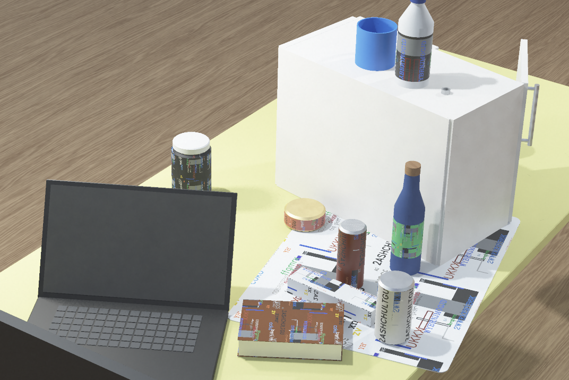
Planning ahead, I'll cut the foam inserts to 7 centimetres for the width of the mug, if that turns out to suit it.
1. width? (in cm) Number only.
8
